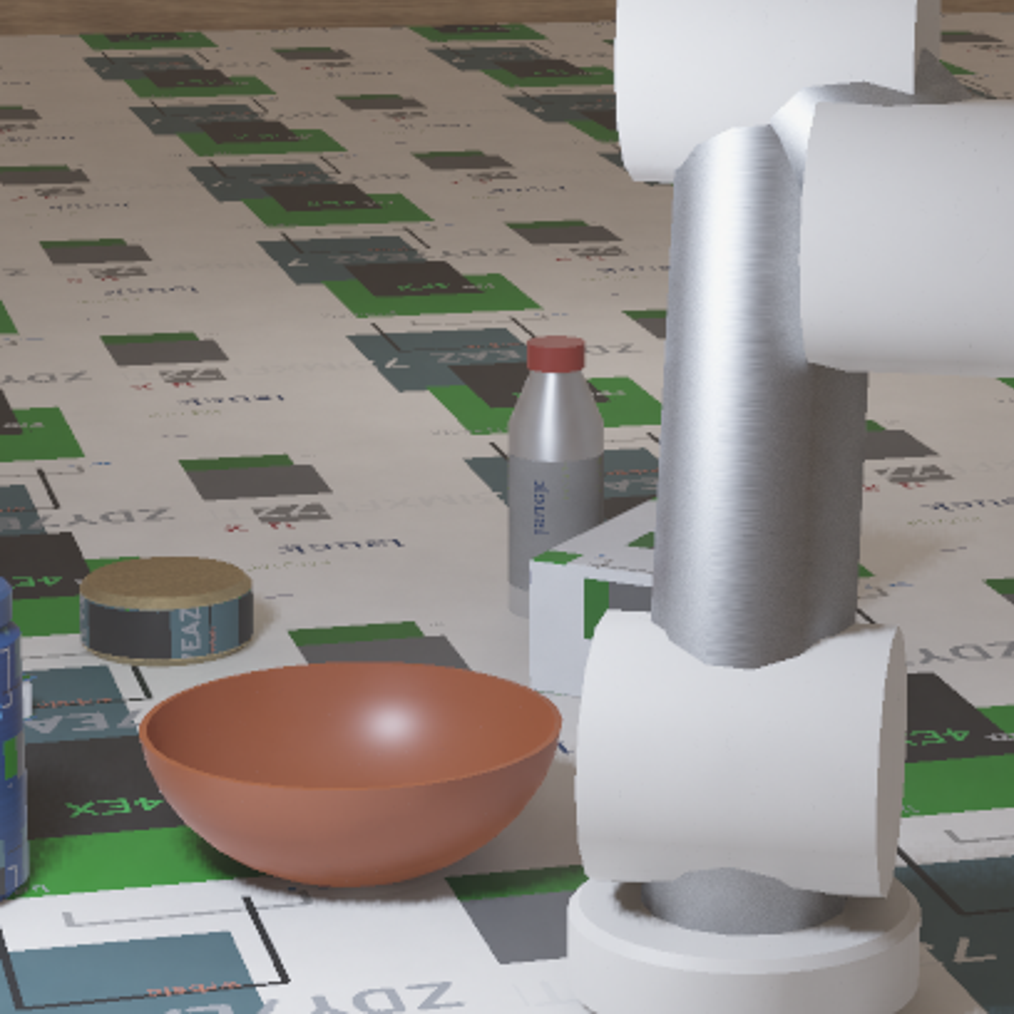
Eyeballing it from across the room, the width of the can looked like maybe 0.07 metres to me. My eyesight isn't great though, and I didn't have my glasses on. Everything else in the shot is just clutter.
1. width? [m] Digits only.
0.08
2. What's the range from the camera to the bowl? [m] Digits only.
1.62
